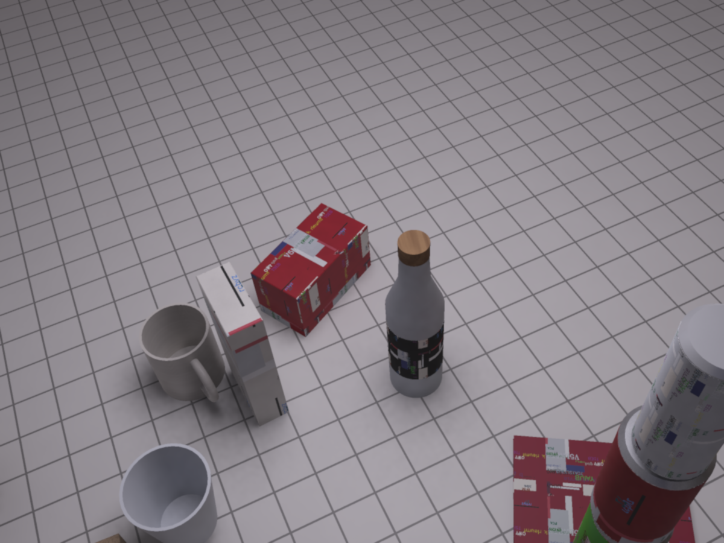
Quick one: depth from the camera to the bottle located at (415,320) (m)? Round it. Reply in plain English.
0.73 metres, roughly.
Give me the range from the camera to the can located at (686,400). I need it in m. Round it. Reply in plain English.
I'd say 0.44 metres.
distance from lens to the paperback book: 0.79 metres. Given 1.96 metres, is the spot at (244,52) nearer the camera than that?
yes
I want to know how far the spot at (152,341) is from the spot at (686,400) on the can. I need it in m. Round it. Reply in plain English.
I'd say 0.59 metres.
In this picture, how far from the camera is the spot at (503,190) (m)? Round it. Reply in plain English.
About 1.04 metres.
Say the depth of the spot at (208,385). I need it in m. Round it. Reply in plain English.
Somewhere near 0.8 metres.
